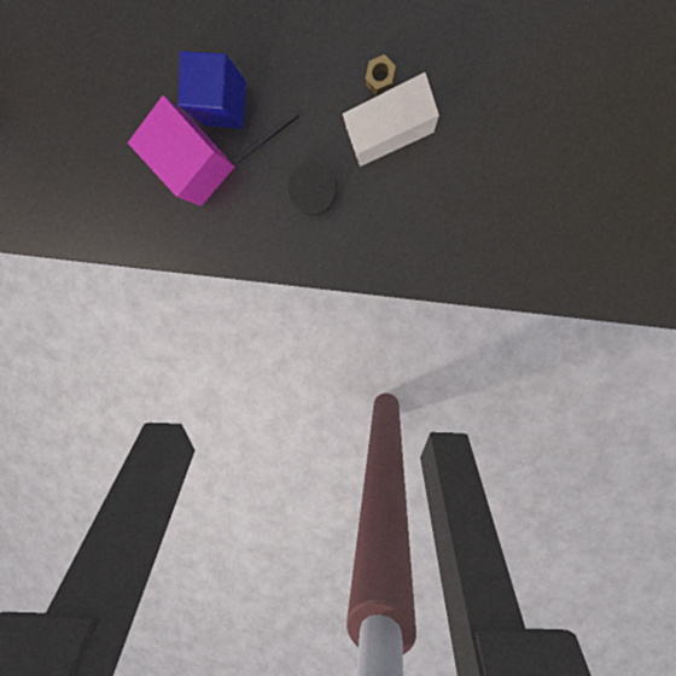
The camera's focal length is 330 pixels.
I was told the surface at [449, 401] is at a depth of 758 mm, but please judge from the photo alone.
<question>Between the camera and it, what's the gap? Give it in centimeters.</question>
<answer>113.7 centimetres</answer>
